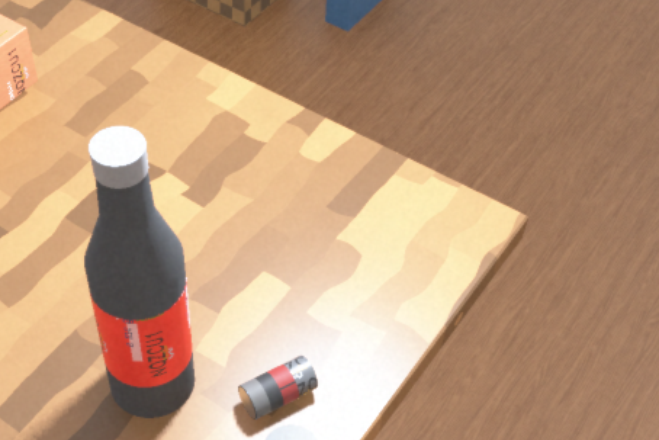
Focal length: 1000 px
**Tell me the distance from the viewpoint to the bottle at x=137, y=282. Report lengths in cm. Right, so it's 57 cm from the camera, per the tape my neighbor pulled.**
57 cm

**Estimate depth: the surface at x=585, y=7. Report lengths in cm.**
approximately 248.3 cm

